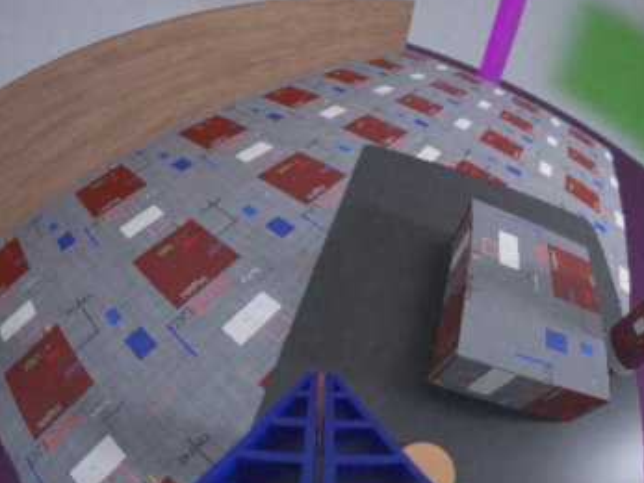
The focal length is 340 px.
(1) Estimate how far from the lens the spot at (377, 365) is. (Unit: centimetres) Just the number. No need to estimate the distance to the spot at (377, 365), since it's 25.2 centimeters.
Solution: 25.2
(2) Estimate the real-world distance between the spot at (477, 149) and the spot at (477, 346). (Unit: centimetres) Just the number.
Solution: 41.5
